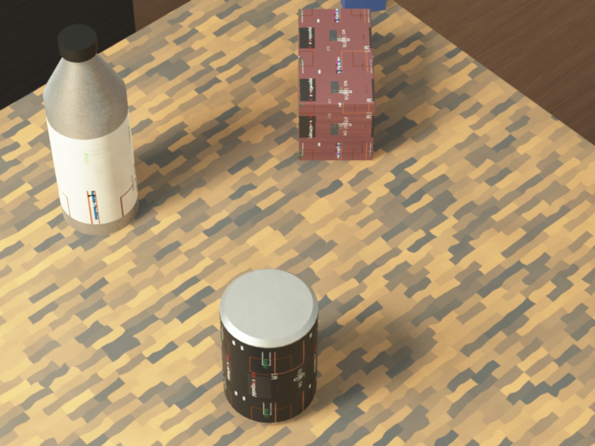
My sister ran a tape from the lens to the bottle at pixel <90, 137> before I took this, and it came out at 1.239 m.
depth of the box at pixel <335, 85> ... 1.347 m
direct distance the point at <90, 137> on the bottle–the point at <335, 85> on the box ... 0.229 m
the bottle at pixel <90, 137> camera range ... 1.239 m
